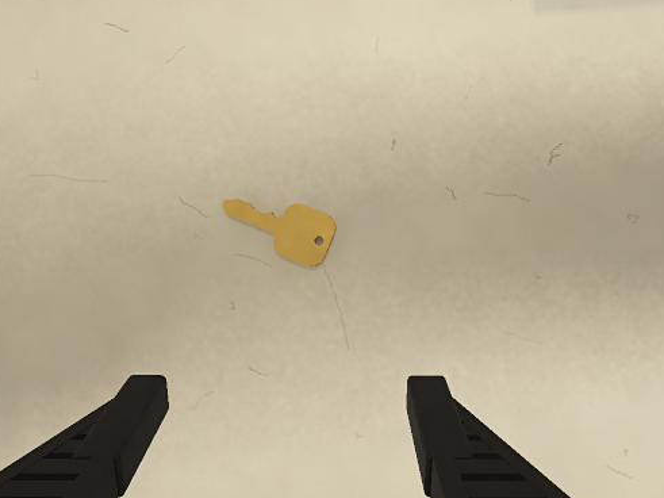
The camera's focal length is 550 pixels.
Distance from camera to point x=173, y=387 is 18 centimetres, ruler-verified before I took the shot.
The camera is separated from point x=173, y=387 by 18 centimetres.
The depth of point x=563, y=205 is 16.3 centimetres.
